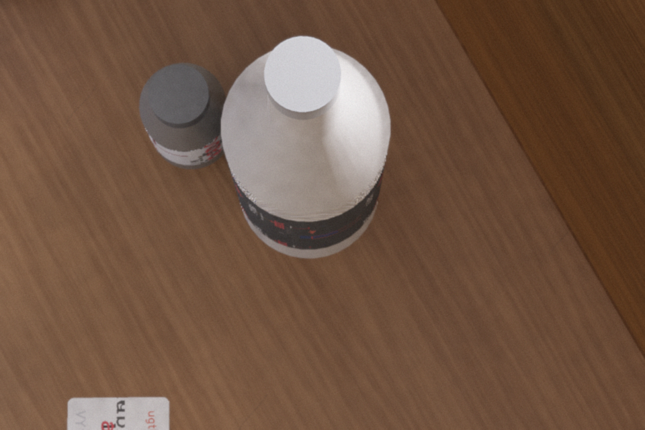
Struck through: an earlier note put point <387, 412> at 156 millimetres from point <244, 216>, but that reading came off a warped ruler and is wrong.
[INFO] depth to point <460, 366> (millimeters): 1044
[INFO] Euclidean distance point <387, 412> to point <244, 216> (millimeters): 130
